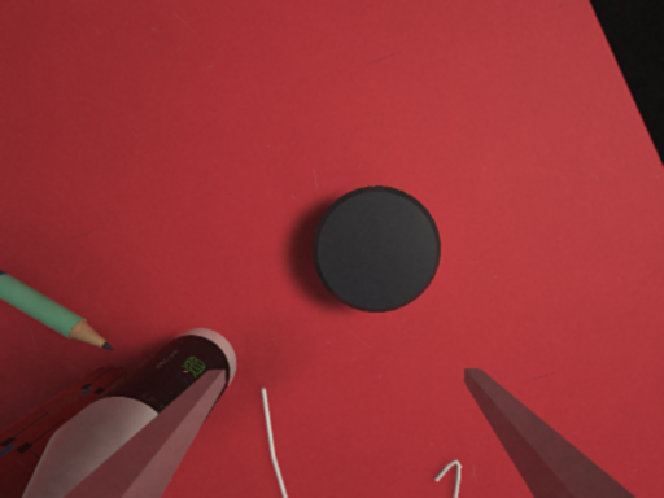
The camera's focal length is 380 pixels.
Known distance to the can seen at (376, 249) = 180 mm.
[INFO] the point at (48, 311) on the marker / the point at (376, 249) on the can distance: 183 mm
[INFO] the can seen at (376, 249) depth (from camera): 180 mm
